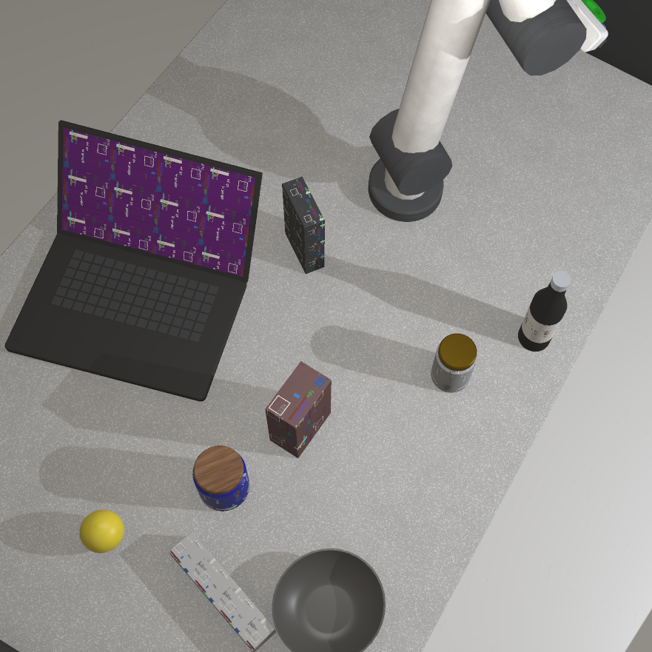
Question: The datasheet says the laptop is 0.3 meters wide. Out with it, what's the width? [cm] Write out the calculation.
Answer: True span = 30.0 cm (as stated)
So the width is 30.0 cm.
